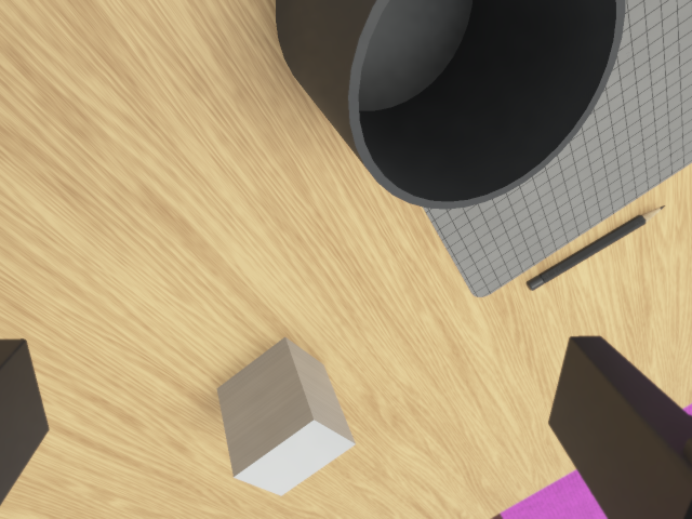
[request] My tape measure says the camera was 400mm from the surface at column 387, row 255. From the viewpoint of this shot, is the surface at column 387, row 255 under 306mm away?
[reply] no
